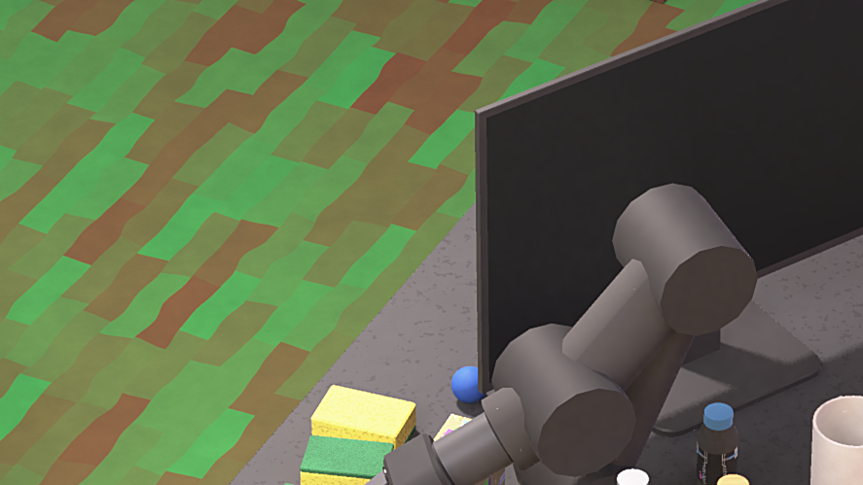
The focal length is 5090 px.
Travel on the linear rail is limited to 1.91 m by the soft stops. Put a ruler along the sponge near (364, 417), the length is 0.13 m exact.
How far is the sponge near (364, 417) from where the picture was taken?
approximately 6.59 m

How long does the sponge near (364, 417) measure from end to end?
0.13 m

